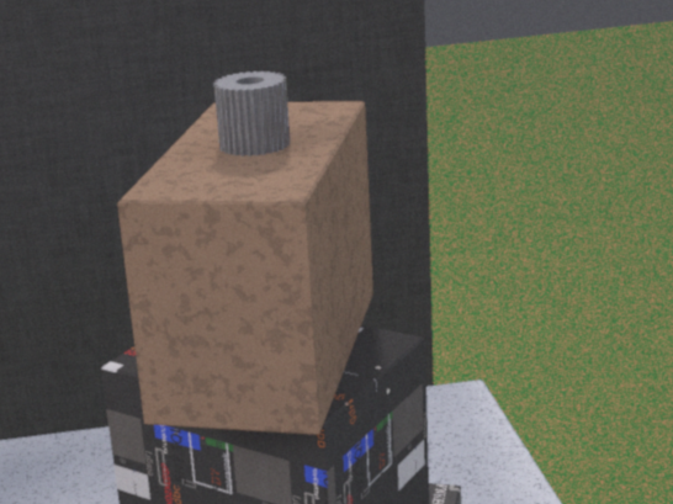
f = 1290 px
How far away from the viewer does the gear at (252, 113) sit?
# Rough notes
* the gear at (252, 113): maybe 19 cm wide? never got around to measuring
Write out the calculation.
Actual size ~ 2.2 cm
Edge pixels: (218, 117), (288, 110)
Size in pixels = sqrt((288 - 218)**2 + (117 - 110)**2) = 70 px
Distance from the camera = focal length * actual size / size in pixels = 1290 * 2.2 / 70 = 40.5 cm
